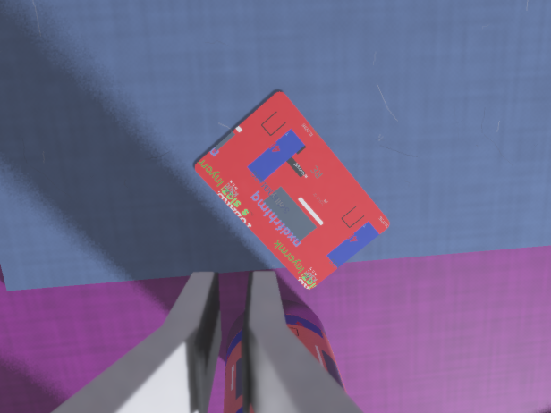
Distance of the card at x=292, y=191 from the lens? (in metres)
0.211 meters
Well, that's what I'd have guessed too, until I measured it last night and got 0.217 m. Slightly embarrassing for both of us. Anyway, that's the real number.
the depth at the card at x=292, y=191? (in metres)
0.217 meters
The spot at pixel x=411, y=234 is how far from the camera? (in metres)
0.229 meters
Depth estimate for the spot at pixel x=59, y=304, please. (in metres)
0.227 meters
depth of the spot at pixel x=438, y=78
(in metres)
0.209 meters
